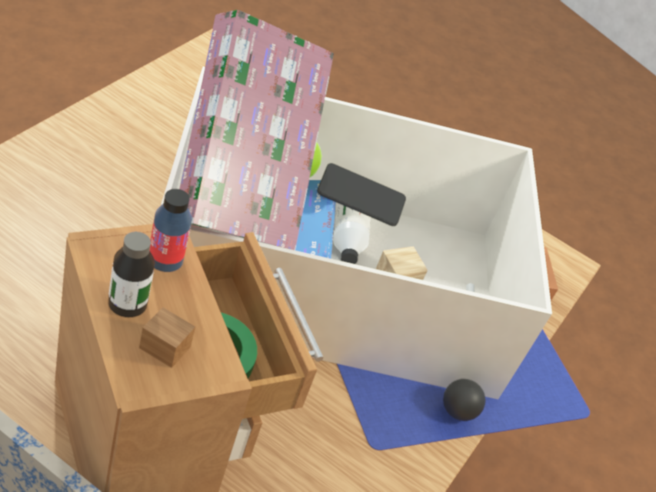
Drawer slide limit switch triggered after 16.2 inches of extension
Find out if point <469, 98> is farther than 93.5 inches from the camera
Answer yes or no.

yes

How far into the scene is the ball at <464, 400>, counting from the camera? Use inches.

59.2

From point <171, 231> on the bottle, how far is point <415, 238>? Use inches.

29.7

